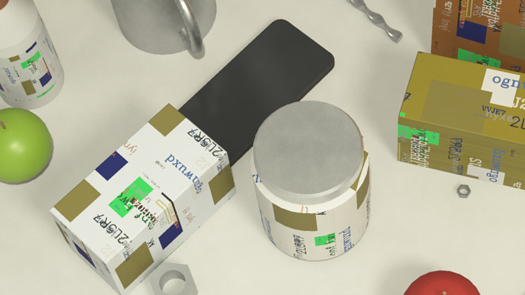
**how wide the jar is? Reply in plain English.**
The jar measures 84mm across.

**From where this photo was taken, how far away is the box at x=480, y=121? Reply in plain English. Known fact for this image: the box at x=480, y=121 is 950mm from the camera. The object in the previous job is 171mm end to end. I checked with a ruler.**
The z-distance from the camera to the box at x=480, y=121 is 950mm.

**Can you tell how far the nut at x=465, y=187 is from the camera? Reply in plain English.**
The distance between the lens and the nut at x=465, y=187 is 1005mm.

